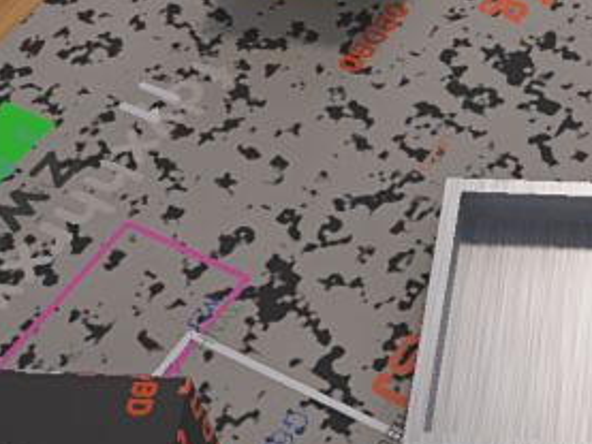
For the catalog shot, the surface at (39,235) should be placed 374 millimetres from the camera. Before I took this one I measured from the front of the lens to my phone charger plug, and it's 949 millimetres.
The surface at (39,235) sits 465 millimetres from the camera.
